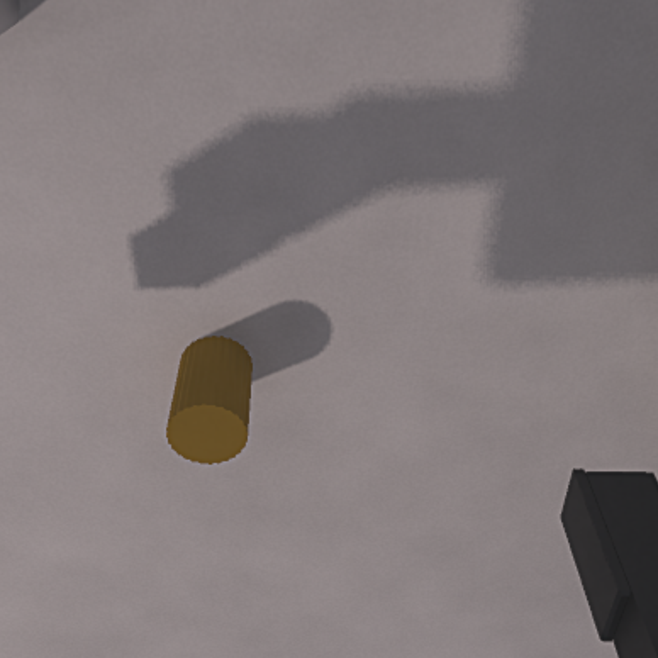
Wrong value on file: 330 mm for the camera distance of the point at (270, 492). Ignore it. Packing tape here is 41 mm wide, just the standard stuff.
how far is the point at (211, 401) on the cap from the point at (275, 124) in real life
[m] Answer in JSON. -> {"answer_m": 0.053}
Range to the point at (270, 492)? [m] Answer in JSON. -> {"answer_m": 0.184}
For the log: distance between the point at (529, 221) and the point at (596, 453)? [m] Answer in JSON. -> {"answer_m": 0.071}
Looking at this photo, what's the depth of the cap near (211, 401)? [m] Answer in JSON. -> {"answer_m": 0.138}
